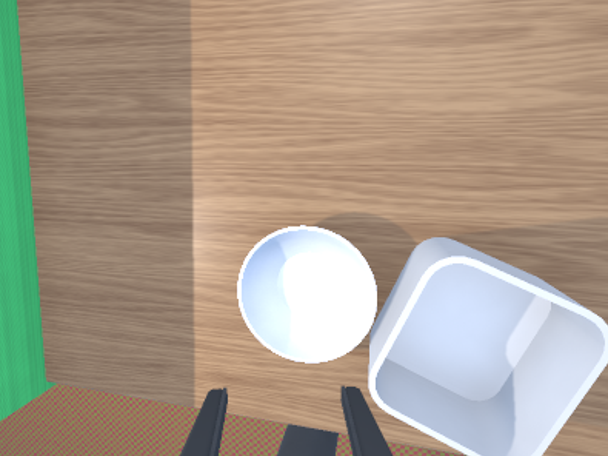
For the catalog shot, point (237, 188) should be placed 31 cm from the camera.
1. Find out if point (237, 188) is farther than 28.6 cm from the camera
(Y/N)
Y
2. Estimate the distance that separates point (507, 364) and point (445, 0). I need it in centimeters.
29.4 cm
